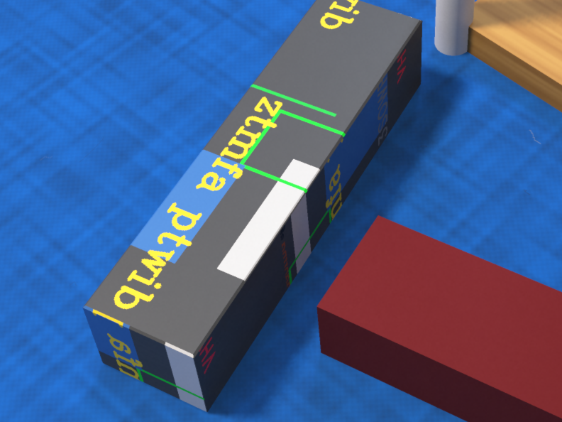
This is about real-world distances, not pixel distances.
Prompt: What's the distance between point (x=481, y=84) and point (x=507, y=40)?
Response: 0.021 m

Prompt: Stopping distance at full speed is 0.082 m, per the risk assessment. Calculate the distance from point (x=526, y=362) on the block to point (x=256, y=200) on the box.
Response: 0.112 m

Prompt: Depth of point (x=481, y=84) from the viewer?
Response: 0.519 m

